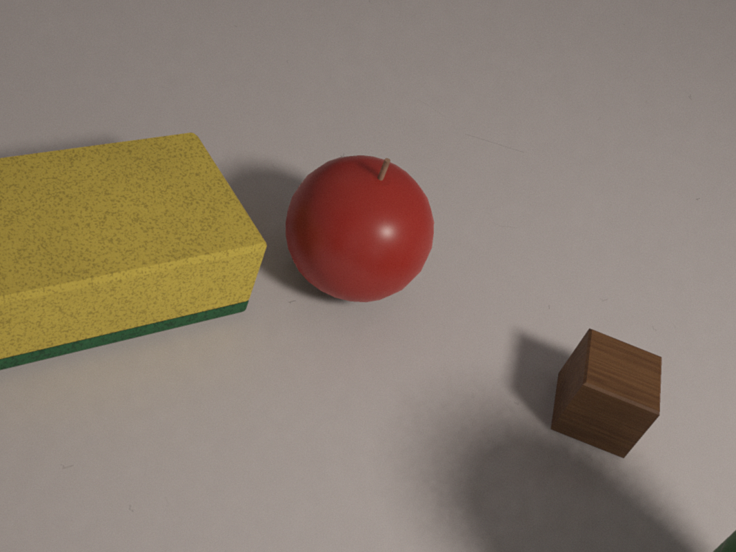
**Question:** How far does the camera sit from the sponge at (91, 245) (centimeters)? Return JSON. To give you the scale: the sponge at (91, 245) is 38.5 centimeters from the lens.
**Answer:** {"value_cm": 38.5}

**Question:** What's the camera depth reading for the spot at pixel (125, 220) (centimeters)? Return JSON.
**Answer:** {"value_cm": 39.9}

